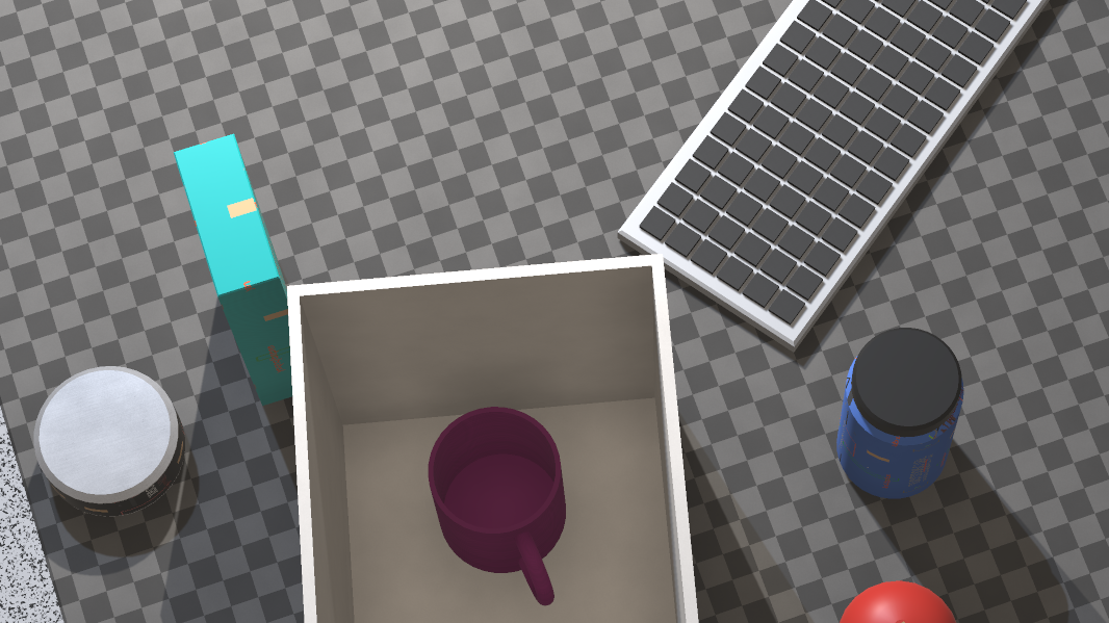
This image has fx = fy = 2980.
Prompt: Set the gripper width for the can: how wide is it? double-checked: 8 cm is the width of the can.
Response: 8 cm.

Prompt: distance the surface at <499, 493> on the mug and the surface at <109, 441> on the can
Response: 22 cm.

